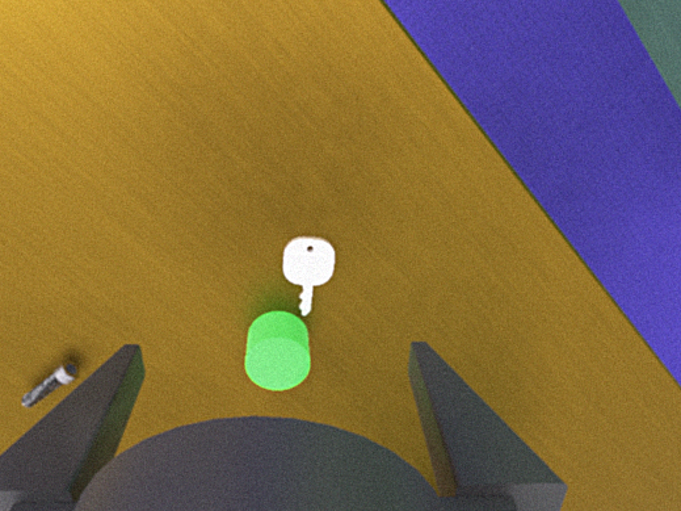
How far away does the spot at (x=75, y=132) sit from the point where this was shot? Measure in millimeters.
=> About 240 millimeters.
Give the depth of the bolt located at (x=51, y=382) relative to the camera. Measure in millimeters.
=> About 285 millimeters.
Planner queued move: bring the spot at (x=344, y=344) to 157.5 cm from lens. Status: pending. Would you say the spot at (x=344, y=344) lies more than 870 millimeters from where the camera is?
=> No.
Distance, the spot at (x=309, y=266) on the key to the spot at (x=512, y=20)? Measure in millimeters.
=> About 785 millimeters.
